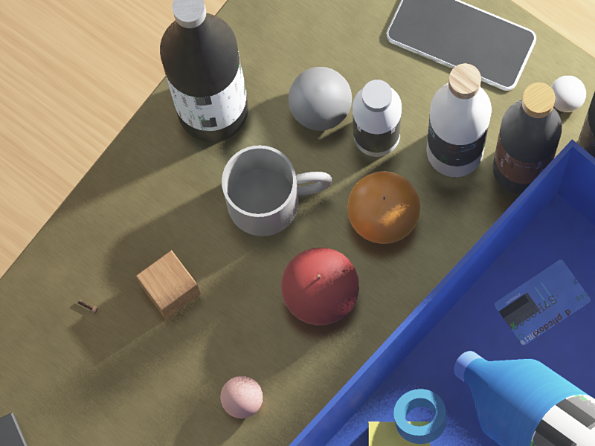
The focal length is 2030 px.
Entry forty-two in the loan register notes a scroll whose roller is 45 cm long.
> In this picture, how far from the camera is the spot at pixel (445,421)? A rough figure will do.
202 cm.
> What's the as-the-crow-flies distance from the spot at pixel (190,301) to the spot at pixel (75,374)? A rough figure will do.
14 cm.
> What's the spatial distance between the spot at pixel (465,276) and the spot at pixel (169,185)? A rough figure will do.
34 cm.
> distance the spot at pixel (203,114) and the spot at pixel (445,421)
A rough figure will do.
39 cm.
